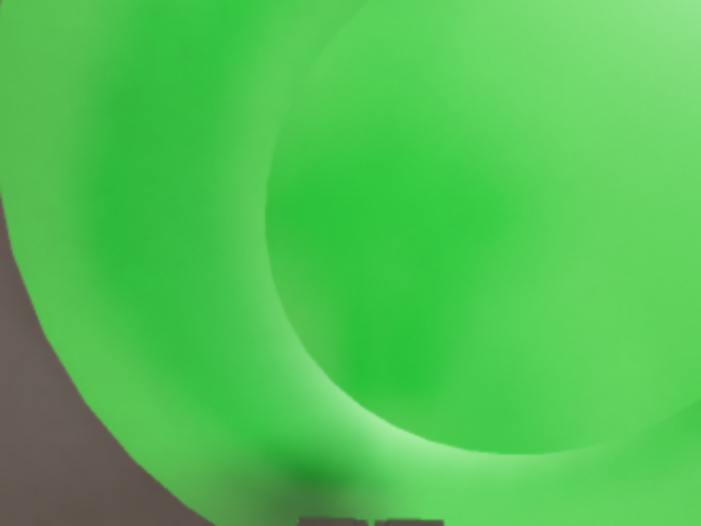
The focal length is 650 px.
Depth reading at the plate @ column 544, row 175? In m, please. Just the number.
0.103
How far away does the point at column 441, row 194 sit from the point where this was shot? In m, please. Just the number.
0.106
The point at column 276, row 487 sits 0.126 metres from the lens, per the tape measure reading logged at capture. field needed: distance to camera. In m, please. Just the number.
0.126
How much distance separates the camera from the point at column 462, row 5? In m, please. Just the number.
0.094
